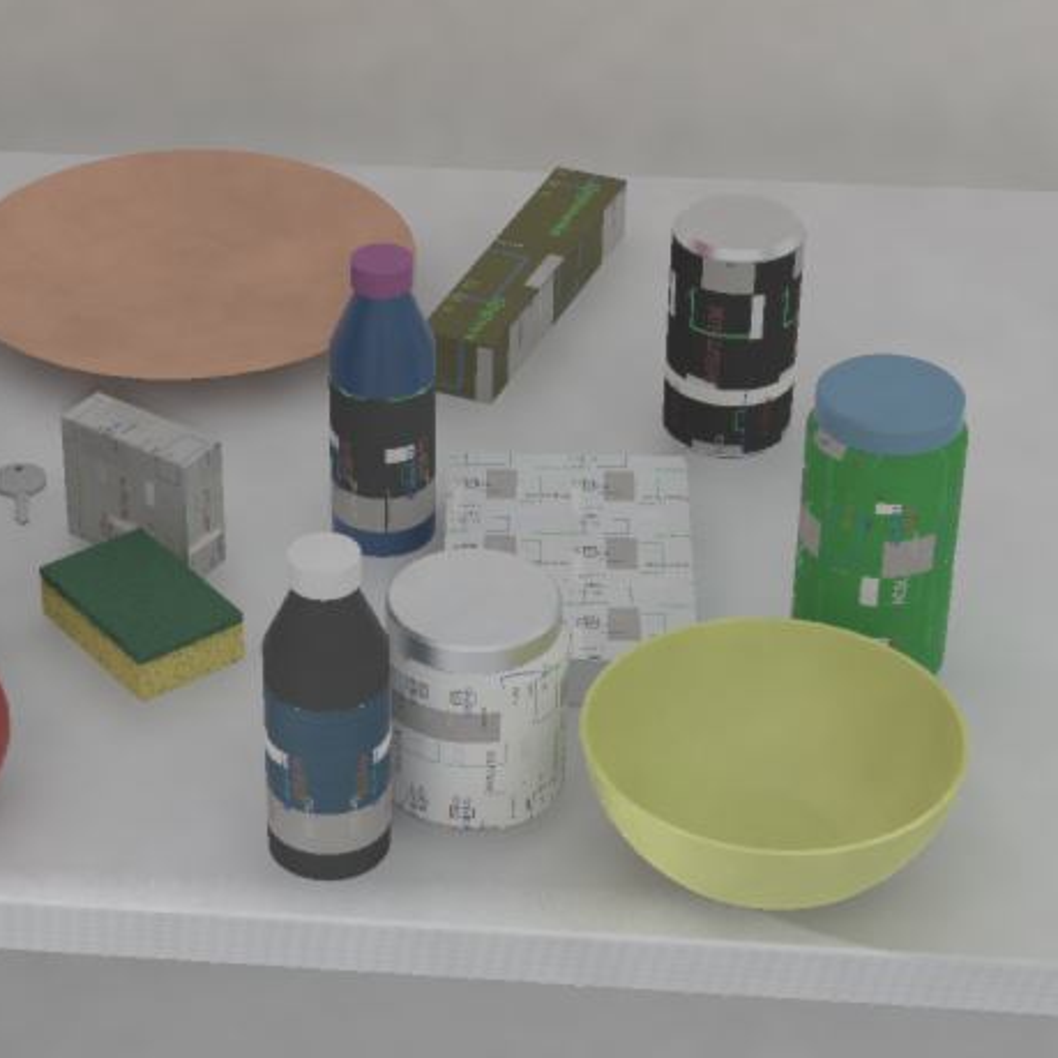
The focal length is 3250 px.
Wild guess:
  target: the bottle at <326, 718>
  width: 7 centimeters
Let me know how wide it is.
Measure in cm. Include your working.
Depth ≈ 135.8 cm
Opposite edges: (263, 707), (388, 705)
Apparent size = √((388 - 263)² + (707 - 705)²) = 125 px
Actual size = depth · apparent size / focal length = 135.8 · 125 / 3250 = 5.2 cm
